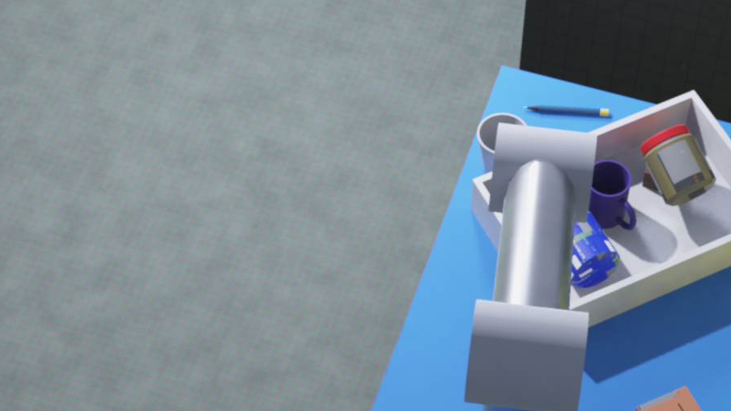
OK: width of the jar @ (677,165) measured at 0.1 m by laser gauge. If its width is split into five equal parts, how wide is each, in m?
0.02 m

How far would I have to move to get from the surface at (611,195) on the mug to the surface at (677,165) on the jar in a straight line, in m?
Around 0.13 m

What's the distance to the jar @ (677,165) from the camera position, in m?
Around 3.42 m

